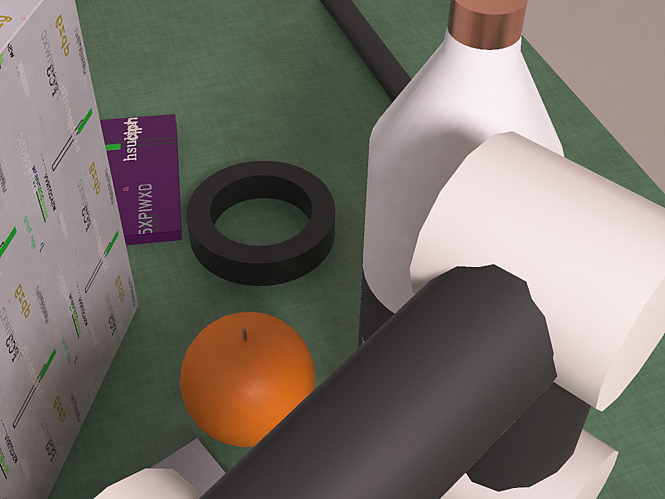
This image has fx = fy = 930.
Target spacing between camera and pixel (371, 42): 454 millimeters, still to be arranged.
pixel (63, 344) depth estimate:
540 millimeters.
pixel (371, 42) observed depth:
845 millimeters.
